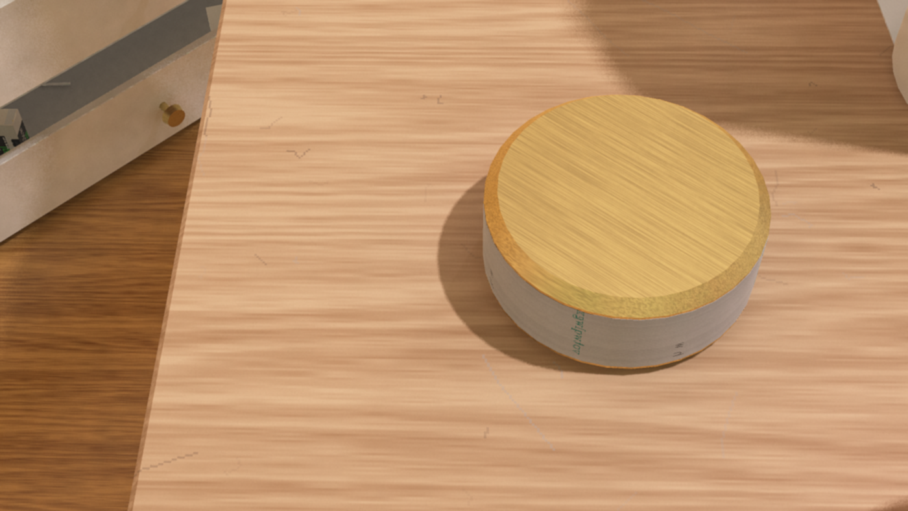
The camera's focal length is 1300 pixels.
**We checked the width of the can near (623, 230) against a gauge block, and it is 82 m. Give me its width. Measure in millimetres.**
I think there's been a mix-up: it looks like 82 millimeters, not 82 m.

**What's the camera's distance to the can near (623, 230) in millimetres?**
376 millimeters.

